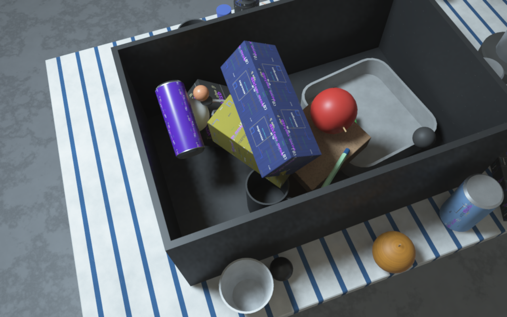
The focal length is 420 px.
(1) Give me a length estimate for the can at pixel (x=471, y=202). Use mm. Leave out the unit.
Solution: 127
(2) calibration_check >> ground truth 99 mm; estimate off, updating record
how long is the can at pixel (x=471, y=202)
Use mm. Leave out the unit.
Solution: 99
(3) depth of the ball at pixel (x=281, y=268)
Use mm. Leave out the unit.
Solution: 579
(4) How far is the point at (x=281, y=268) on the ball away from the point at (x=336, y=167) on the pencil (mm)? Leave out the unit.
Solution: 157
